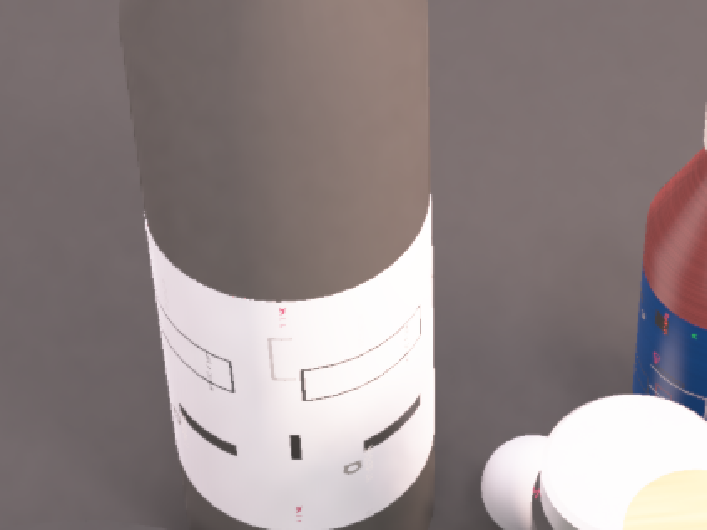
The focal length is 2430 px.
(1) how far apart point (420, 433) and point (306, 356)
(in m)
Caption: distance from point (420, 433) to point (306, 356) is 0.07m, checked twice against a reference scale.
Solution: 0.07 m
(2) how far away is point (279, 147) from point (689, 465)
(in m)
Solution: approx. 0.139 m
